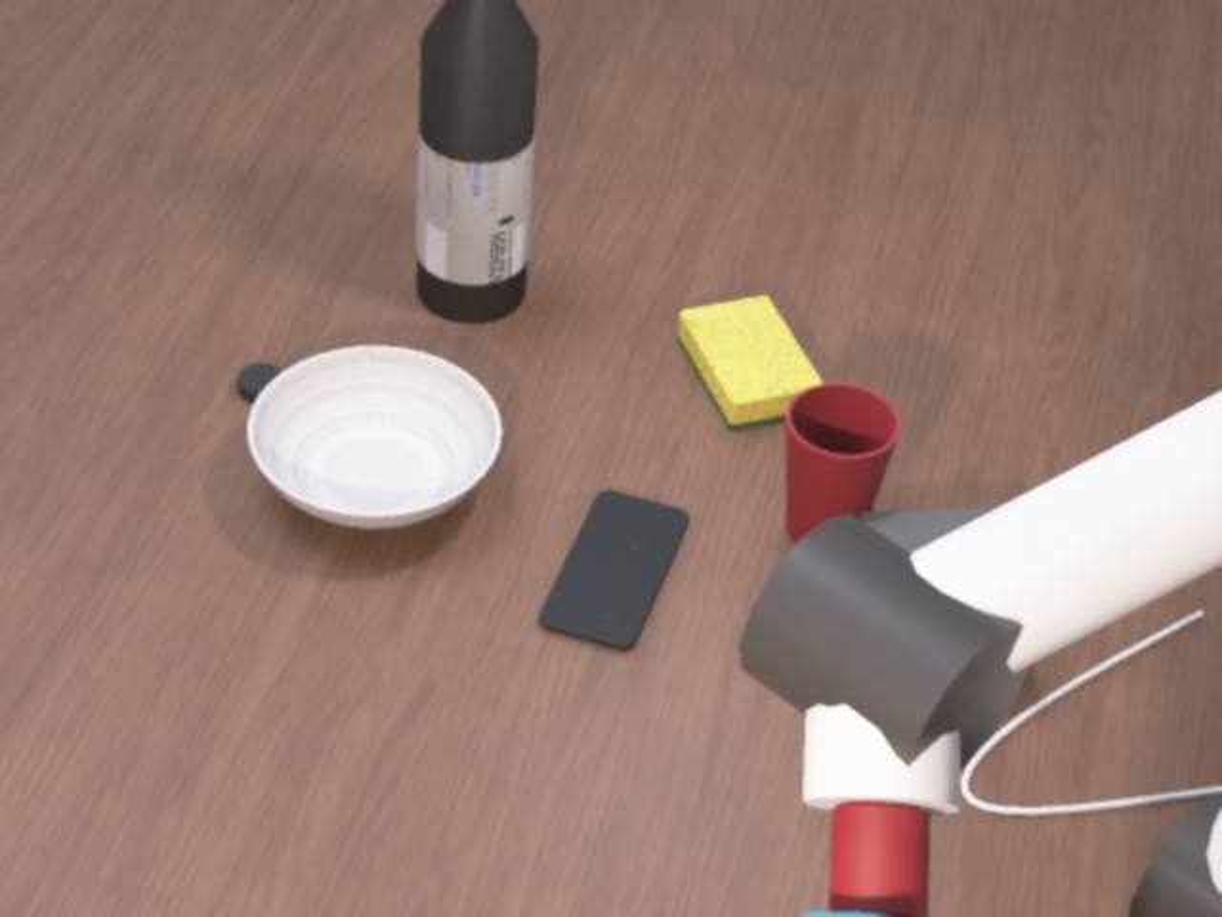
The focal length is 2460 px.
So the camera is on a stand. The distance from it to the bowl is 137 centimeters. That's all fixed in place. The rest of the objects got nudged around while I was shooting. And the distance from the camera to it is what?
137 centimeters
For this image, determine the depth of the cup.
131 centimeters
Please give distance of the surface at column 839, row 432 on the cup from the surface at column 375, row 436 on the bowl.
26 centimeters
